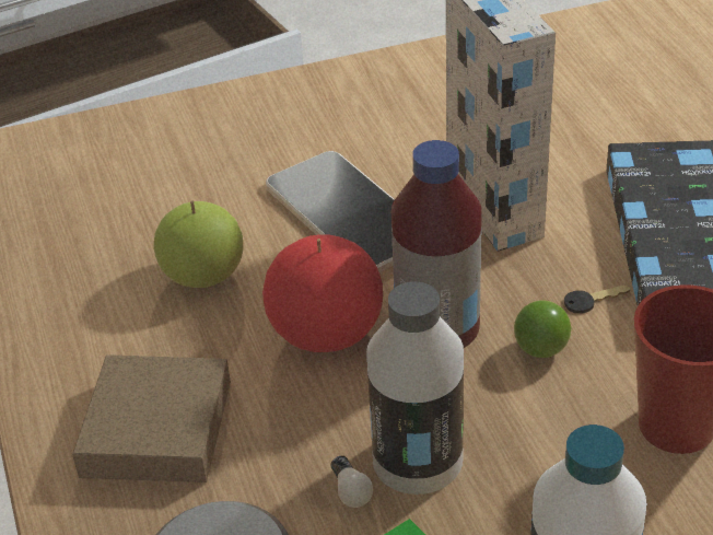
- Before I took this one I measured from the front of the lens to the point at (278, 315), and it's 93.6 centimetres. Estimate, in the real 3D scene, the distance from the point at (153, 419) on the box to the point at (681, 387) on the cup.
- 33.6 centimetres
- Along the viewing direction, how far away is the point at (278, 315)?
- 93.6 centimetres.
